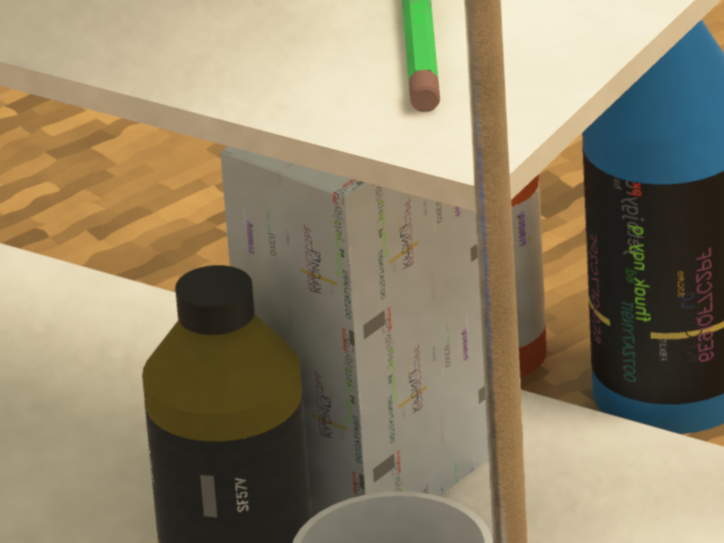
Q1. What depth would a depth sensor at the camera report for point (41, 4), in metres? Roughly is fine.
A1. 1.9

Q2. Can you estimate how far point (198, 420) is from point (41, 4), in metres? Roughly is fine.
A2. 0.2

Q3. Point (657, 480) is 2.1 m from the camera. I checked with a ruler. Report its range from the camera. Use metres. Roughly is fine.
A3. 2.1

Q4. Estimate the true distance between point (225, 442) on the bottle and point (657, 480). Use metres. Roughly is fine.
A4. 0.2

